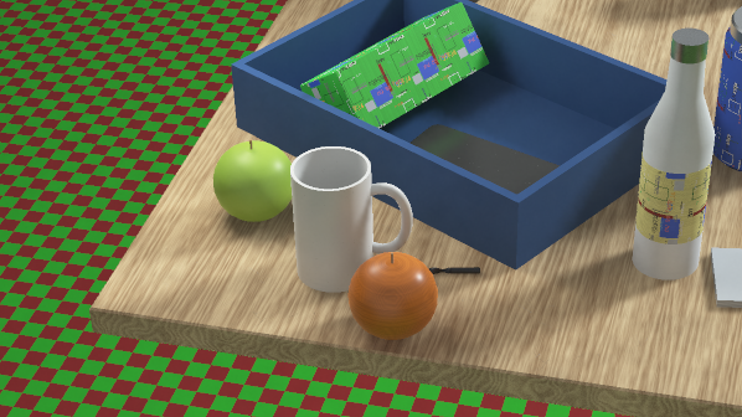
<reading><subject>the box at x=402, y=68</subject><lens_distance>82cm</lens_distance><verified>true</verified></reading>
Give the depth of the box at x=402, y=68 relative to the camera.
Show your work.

Distance ≈ 82.0 cm (from the question)
Answer: 82.0 cm
